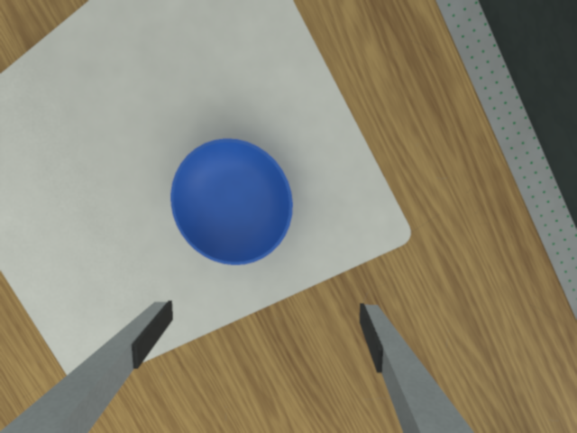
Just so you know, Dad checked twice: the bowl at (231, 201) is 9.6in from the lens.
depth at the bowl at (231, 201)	9.6in.
